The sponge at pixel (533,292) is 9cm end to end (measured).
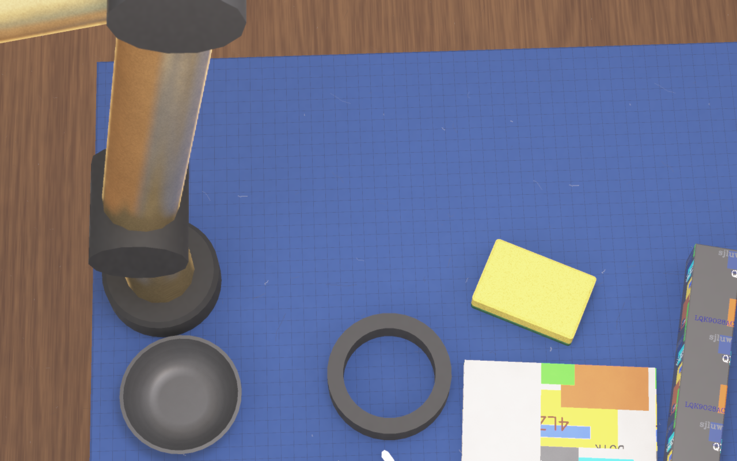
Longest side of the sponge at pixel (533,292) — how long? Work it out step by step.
Real size = 9.0 cm (given)
So the length is 9.0 cm.
